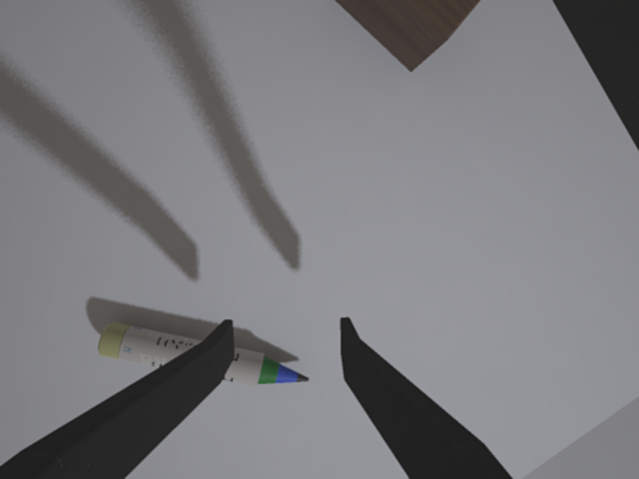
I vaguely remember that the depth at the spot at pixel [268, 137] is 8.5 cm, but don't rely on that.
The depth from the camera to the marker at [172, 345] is 17.1 cm.
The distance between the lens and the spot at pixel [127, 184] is 17.1 cm.
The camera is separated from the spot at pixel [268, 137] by 17.2 cm.
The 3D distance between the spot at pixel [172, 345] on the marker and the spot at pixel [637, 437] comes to 24.2 cm.
